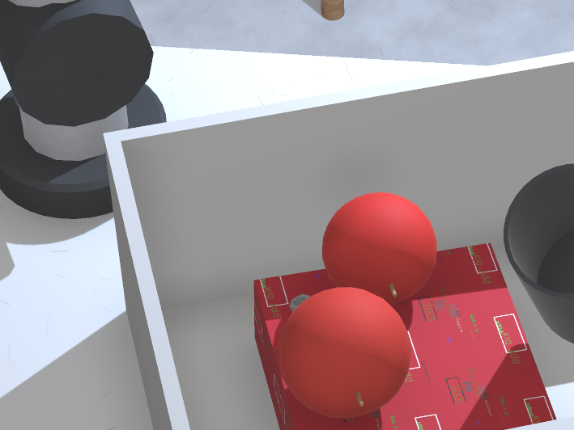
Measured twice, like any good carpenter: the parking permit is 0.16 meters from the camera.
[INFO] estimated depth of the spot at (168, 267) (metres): 1.6
